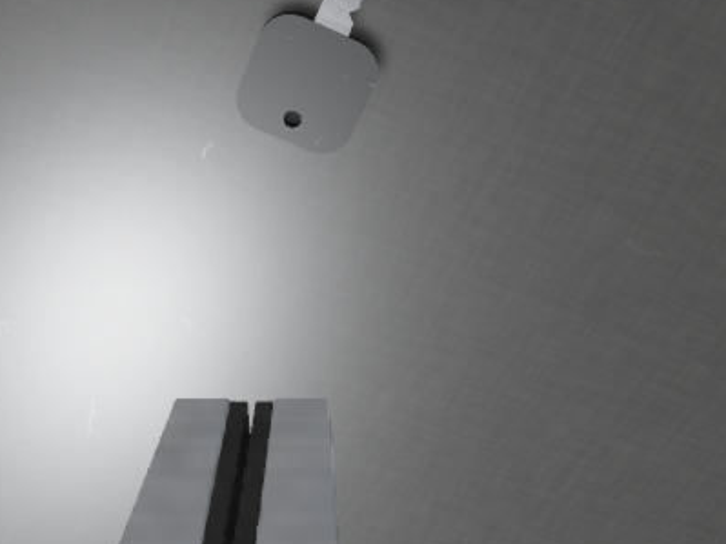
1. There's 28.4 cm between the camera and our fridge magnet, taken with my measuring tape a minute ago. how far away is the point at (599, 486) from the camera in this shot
23.5 cm
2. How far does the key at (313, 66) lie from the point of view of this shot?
17 cm
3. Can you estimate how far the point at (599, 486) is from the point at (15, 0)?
19.6 cm
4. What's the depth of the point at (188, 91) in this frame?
17.5 cm
